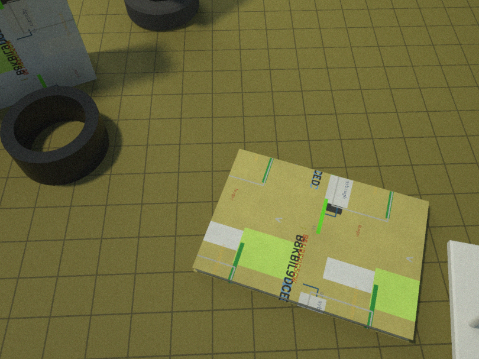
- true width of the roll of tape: 9.8cm.
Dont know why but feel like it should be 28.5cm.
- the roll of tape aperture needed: 9.8cm.
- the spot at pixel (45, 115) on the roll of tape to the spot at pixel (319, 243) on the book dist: 34.5cm.
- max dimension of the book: 21.3cm.
